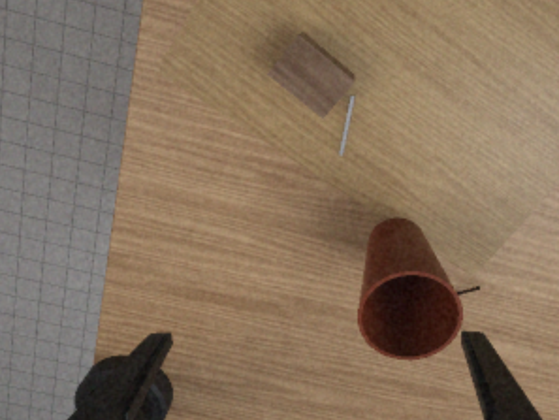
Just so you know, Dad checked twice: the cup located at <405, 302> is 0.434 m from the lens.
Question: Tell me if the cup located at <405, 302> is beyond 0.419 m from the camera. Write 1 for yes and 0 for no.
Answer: 1

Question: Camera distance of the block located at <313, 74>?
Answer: 0.368 m

